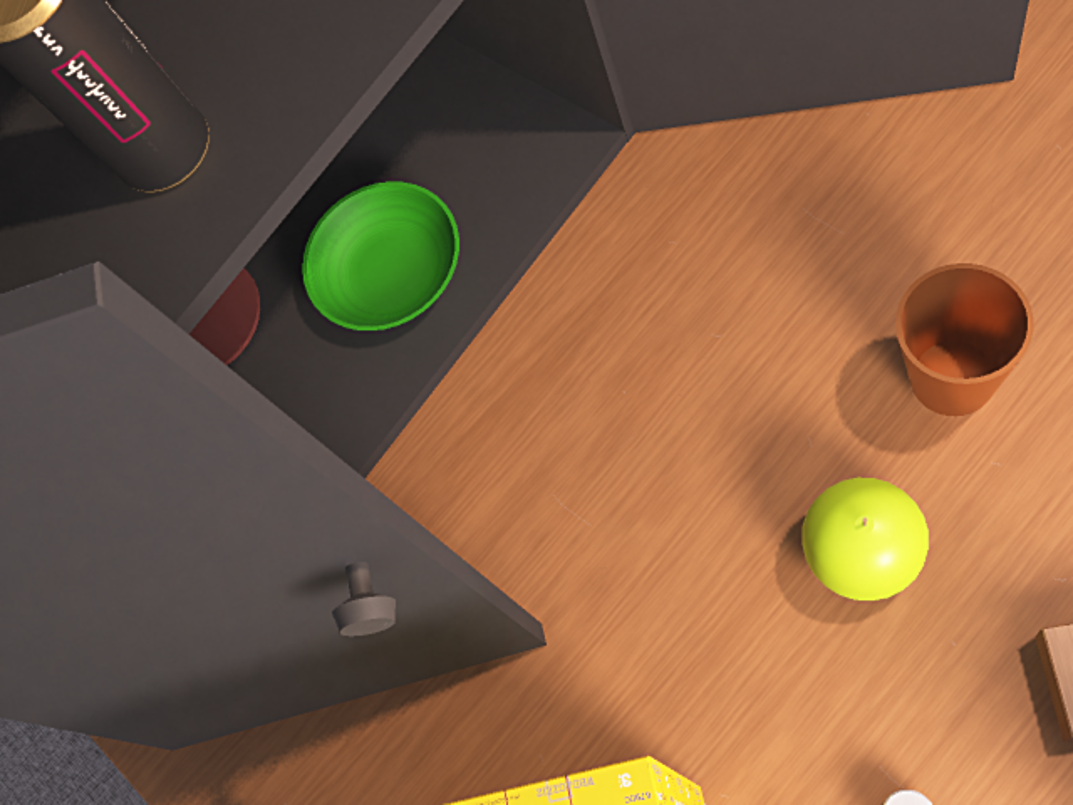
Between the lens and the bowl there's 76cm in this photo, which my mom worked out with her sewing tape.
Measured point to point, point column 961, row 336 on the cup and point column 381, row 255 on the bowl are 33.6cm apart.
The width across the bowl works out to 9.7cm.
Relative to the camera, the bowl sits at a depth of 76cm.
